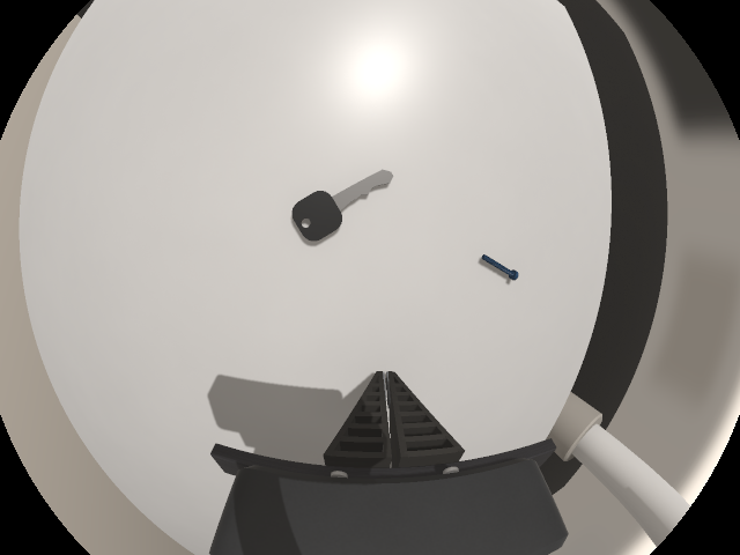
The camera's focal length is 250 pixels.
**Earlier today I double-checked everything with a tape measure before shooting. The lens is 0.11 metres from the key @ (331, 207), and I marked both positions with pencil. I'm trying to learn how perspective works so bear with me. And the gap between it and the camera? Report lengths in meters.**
0.11 metres

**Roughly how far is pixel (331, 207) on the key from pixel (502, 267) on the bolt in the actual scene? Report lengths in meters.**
0.1 metres

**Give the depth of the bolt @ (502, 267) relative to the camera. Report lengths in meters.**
0.13 metres

